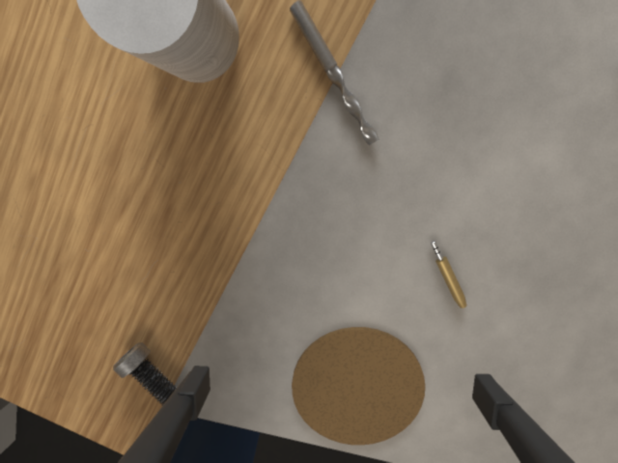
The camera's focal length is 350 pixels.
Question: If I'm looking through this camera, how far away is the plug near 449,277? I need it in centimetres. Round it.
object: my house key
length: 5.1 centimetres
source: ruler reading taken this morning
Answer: Roughly 24 centimetres from the viewpoint.

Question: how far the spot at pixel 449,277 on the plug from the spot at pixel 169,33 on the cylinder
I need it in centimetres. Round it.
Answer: About 21 centimetres, straight-line.

